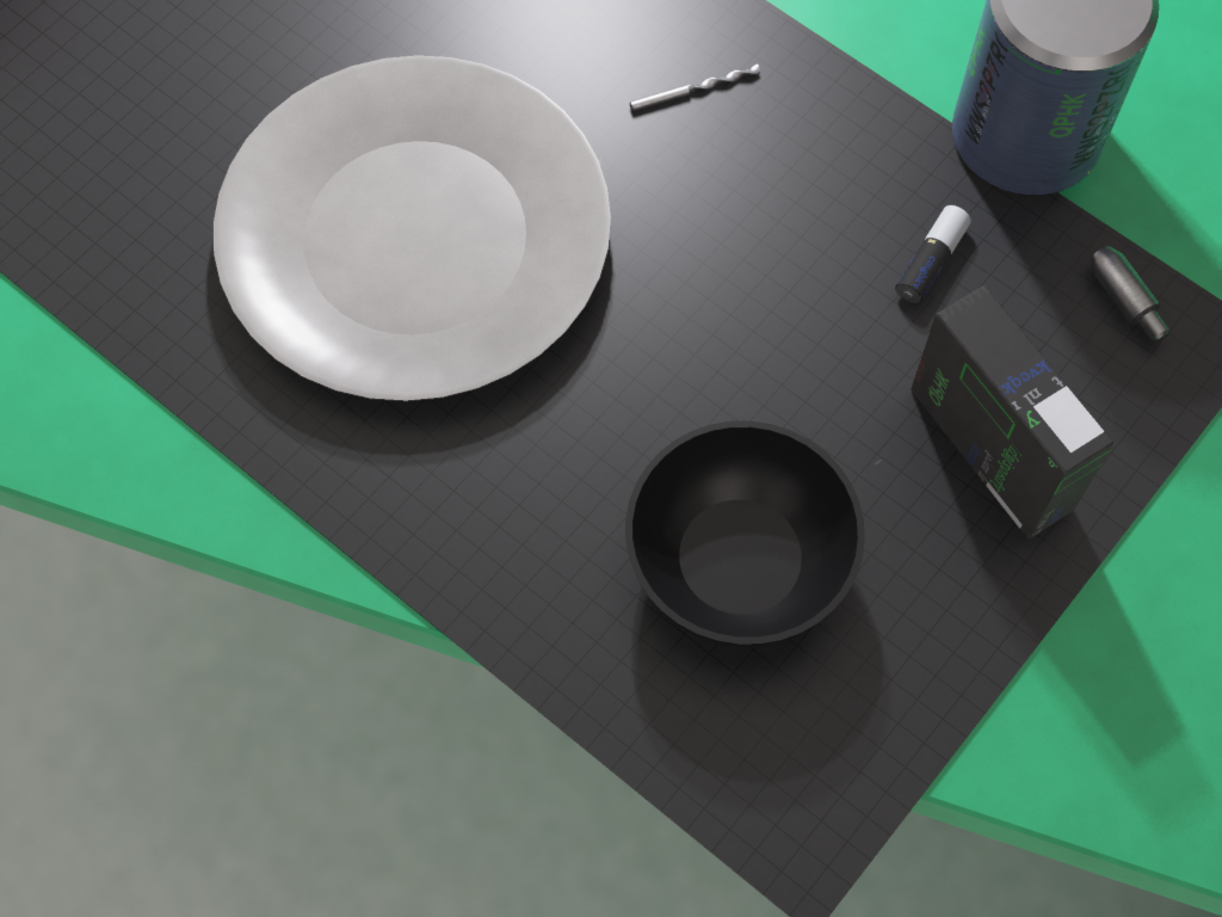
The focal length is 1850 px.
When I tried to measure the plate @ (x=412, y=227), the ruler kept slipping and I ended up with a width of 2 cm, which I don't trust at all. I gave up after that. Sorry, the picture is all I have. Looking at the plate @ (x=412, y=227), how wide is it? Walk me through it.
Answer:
Depth ~ 87.1 cm
Endpoints: (214, 227), (609, 227)
Span in the image = 609 - 214 = 395 px
Actual span = depth * span in the image / focal length = 87.1 * 395 / 1850 = 18.6 cm
